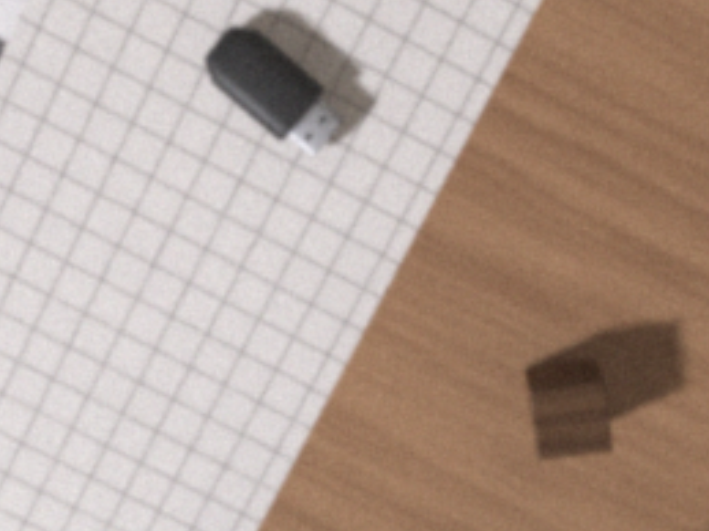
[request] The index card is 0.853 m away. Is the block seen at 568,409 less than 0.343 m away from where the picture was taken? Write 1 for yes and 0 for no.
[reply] 1
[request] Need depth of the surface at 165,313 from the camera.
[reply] About 0.315 m from the camera.
